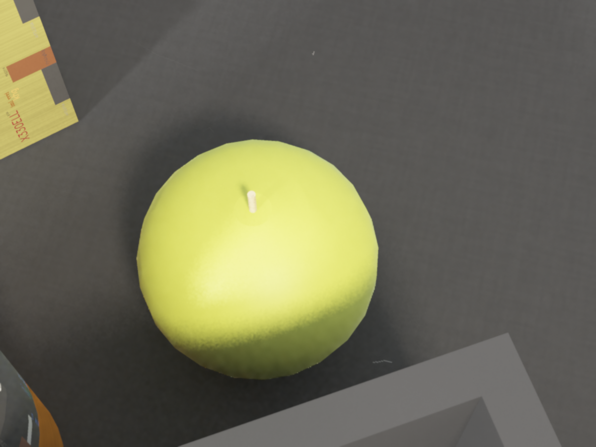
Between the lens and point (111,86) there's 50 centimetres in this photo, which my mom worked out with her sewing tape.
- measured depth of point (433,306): 44.9 centimetres
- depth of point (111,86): 50 centimetres
